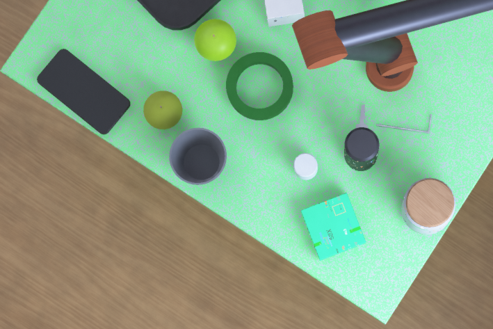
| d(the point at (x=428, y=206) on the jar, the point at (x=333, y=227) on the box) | 0.17 metres |
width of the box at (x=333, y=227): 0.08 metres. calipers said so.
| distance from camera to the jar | 2.85 metres |
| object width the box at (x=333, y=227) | 0.08 metres |
